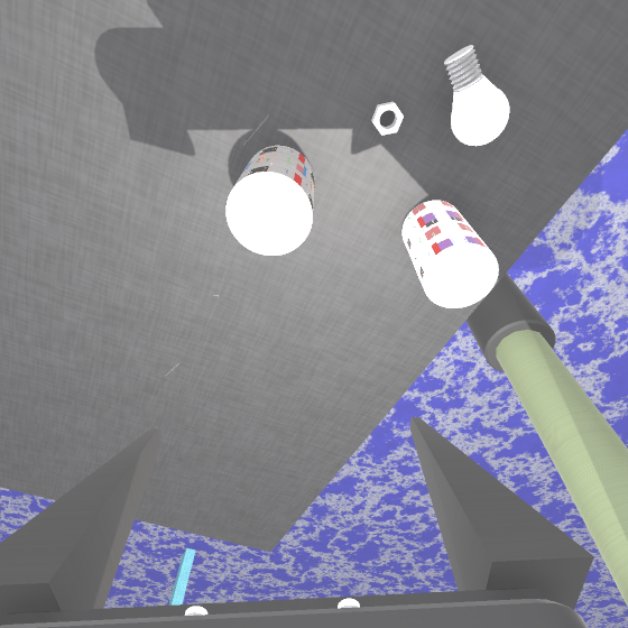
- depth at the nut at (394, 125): 0.38 m.
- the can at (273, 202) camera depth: 0.325 m.
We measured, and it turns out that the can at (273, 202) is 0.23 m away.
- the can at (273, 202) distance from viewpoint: 0.23 m.
